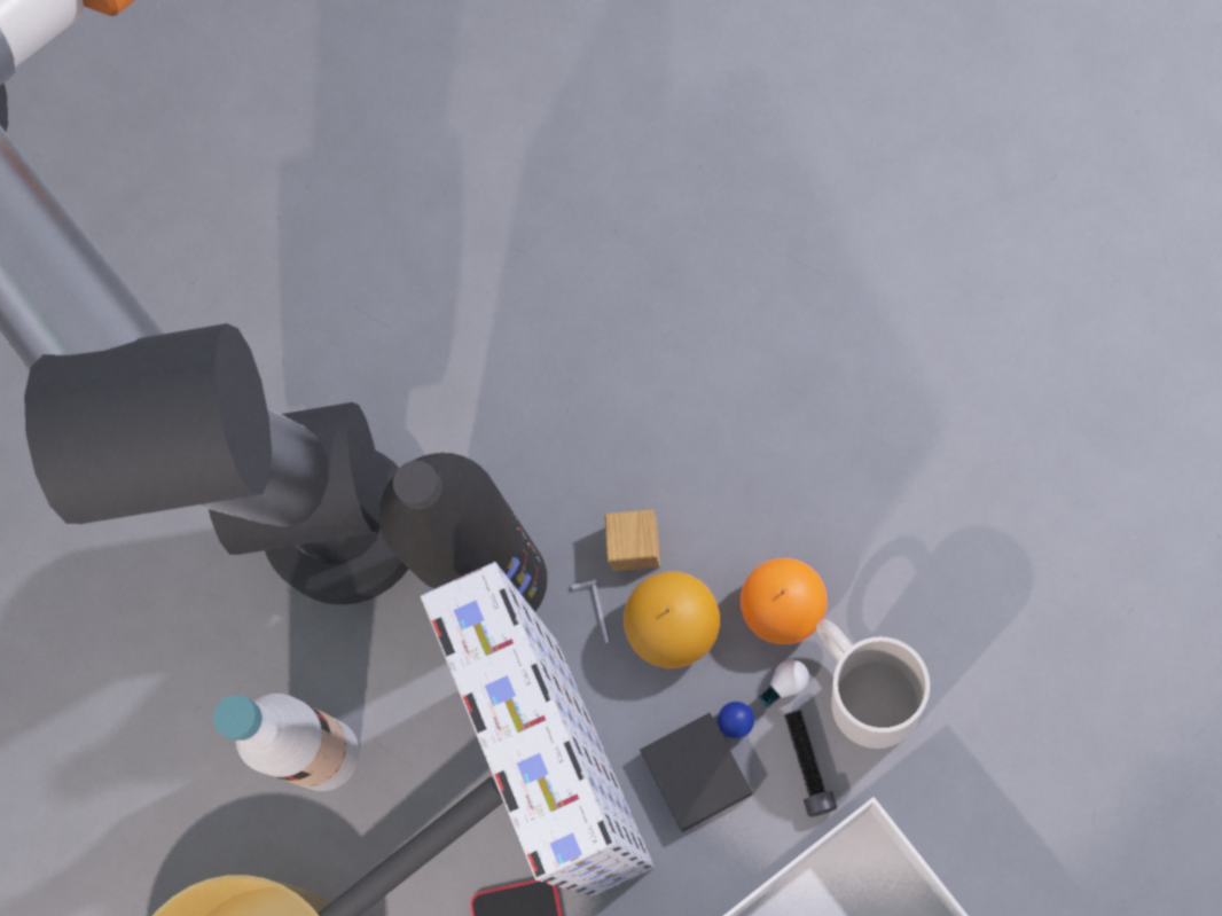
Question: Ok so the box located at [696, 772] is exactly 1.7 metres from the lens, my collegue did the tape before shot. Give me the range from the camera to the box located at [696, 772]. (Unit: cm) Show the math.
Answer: Distance from the camera ≈ 170.0 cm (from the question)
No estimate is needed, so the answer is 170.0 cm.
